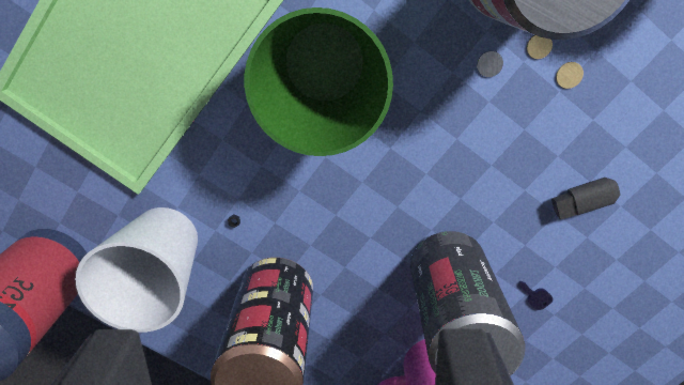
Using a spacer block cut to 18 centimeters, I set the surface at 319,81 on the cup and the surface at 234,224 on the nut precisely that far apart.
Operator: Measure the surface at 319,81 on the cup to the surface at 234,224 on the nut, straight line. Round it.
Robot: I get 18 centimeters.
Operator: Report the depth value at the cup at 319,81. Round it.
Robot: Depth: 48 centimeters.
